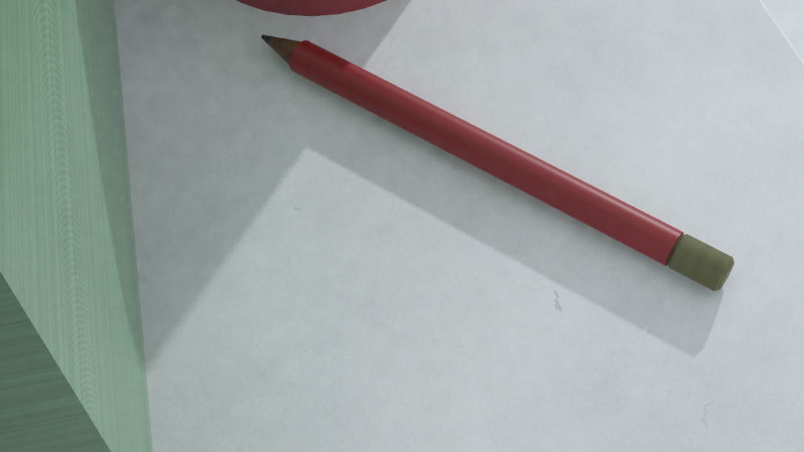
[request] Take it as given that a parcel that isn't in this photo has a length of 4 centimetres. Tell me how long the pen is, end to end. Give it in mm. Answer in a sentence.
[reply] The longest visible dimension of the pen is 145 mm.
